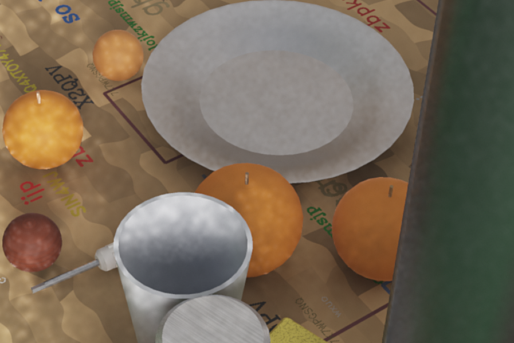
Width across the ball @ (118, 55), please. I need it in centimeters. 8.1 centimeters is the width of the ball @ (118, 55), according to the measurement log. 8.1cm.
